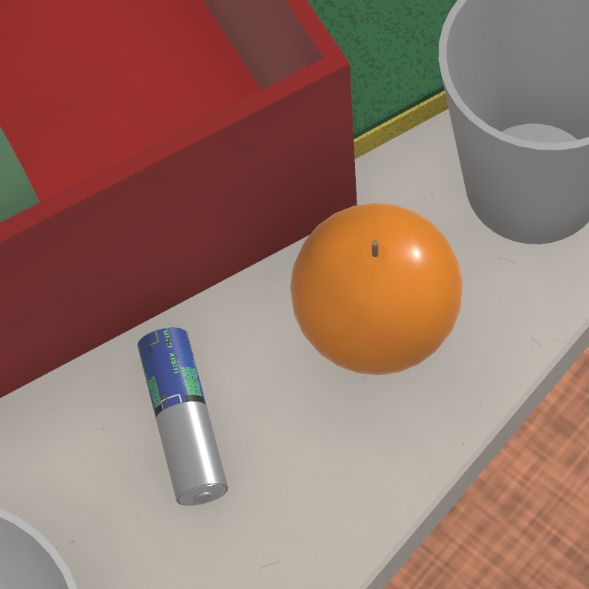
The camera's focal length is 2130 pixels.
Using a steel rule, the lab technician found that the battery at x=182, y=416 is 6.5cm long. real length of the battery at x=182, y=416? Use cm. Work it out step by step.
Physical span ~ 6.5 cm, as given
No estimate is needed, so the answer is 6.5 cm.
